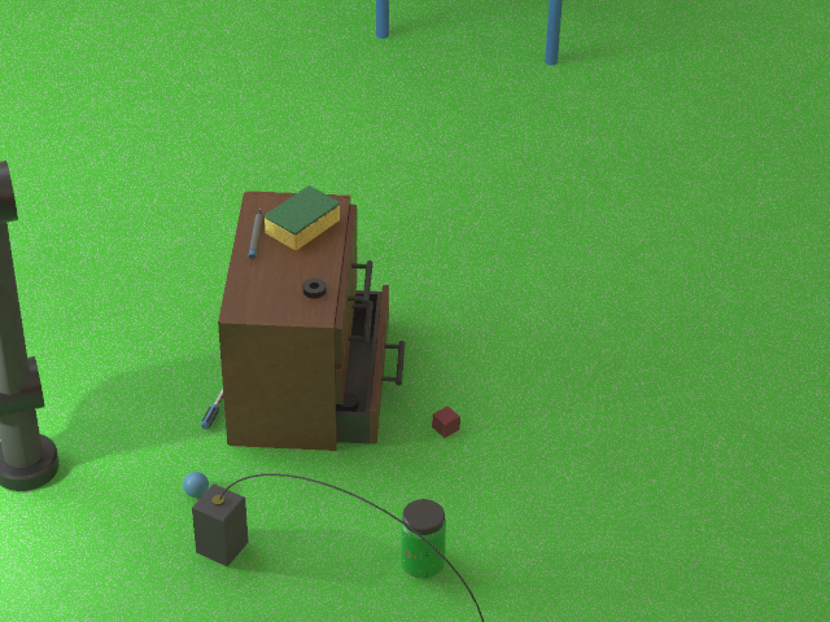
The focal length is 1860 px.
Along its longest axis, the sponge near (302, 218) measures 0.12 m.
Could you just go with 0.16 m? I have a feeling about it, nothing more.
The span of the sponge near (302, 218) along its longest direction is 0.12 m.
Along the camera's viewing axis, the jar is 2.88 m out.
